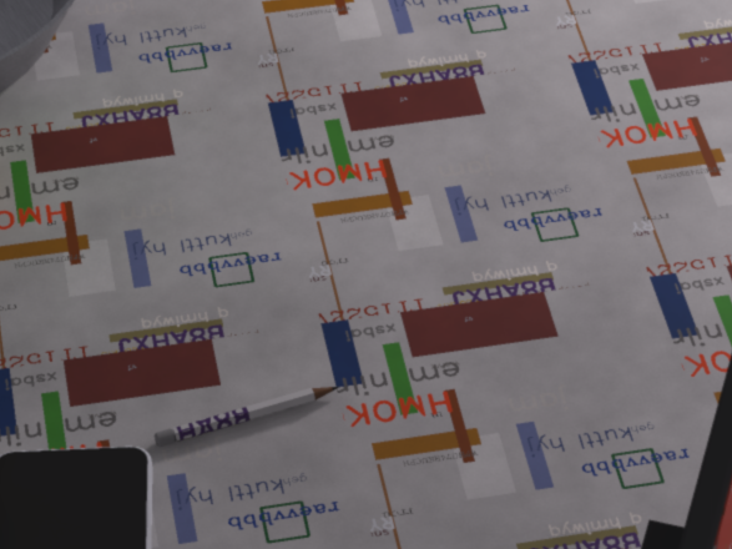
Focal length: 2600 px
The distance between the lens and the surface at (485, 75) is 4.8 feet.
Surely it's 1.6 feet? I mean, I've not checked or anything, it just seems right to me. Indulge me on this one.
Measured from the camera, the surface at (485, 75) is 4.8 feet away.
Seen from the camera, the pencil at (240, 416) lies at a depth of 4.2 feet.
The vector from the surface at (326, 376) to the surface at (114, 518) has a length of 0.5 feet.
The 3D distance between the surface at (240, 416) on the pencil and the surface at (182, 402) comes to 0.1 feet.
